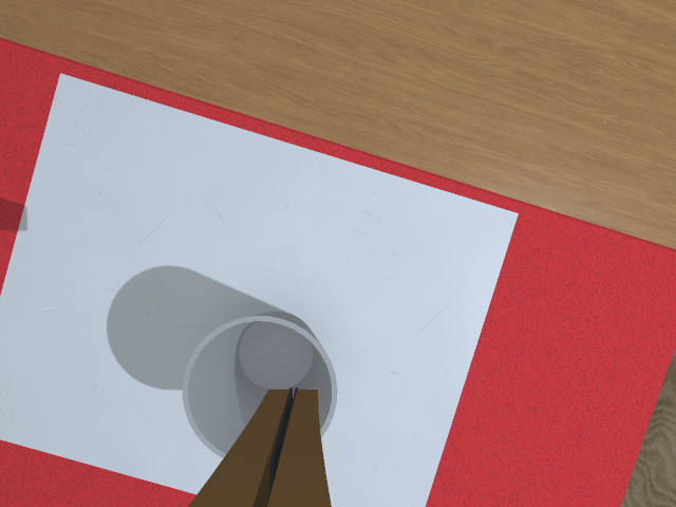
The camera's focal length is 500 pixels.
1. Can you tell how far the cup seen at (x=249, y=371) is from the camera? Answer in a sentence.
The cup seen at (x=249, y=371) is at a depth of 357 millimeters.
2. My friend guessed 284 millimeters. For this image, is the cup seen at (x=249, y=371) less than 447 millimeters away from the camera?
yes
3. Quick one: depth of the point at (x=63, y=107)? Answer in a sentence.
The depth at the point at (x=63, y=107) is 349 millimeters.
